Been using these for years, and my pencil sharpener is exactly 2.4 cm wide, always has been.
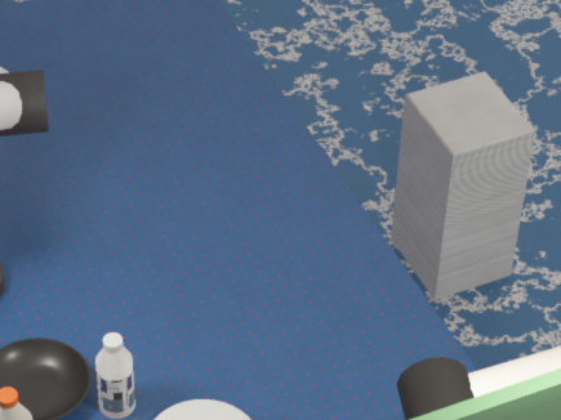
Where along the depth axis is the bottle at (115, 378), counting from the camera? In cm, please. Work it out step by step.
True size ≈ 5.7 cm
Edge pixels: (96, 377), (134, 374)
Size in pixels = √((134 - 96)² + (377 - 374)²) = 38 px
Focal length ≈ 1740 px
Depth = focal length · true size / size in pixels = 1740 · 5.7 / 38 = 261.0 cm
